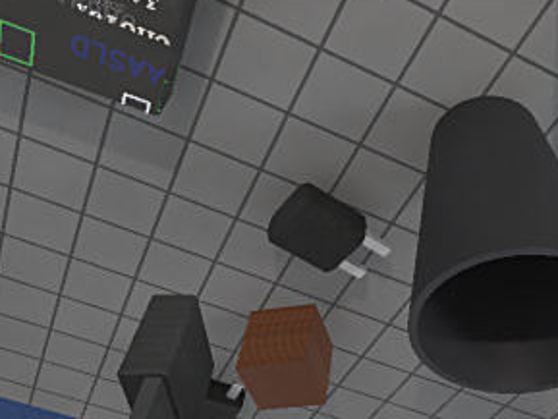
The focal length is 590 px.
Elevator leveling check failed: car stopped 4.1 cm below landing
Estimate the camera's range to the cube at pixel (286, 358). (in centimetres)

34.3

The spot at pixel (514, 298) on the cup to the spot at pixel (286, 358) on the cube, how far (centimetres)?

14.7

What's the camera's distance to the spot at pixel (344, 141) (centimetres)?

28.7

